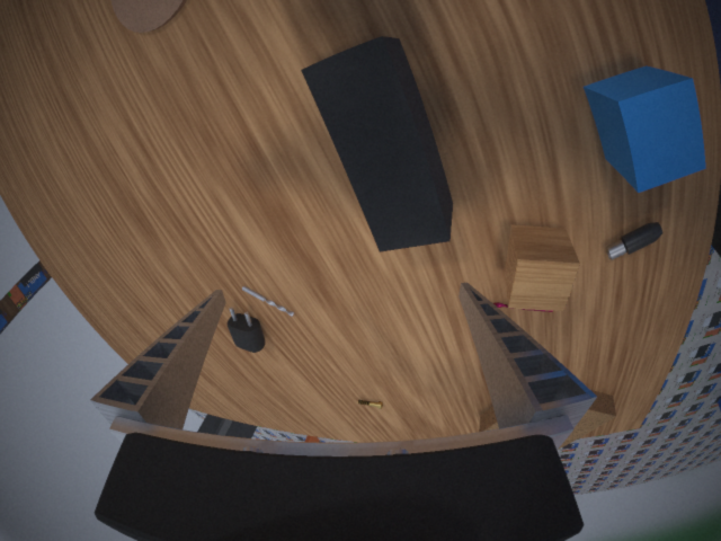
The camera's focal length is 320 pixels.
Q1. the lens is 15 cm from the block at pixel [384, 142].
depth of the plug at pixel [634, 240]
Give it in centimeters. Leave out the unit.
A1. 16.6

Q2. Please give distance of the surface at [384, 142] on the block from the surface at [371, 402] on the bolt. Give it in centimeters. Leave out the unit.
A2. 36.4

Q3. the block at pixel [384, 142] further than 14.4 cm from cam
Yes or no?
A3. Yes

